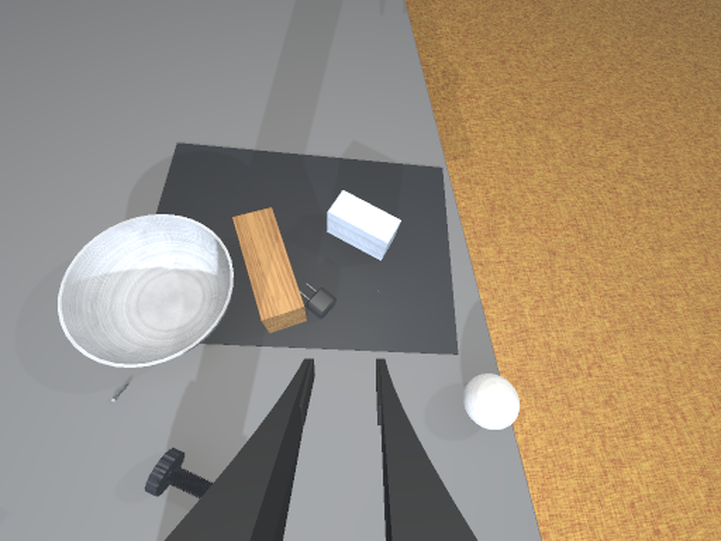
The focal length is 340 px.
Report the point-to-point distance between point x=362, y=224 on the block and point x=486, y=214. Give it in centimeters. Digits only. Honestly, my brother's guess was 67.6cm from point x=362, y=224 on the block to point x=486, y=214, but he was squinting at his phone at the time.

96.2

